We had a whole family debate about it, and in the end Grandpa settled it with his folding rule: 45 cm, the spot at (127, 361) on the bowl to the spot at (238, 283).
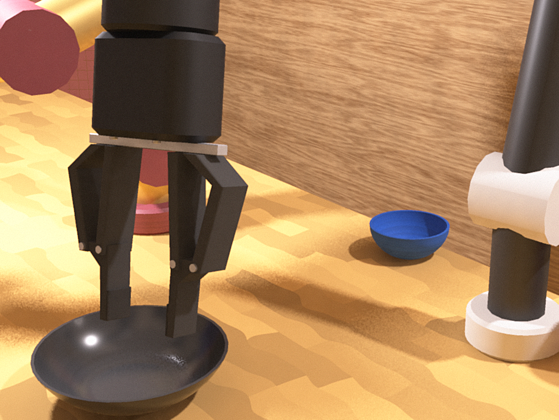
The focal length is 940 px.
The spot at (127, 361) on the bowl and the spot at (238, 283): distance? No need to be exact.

45 cm

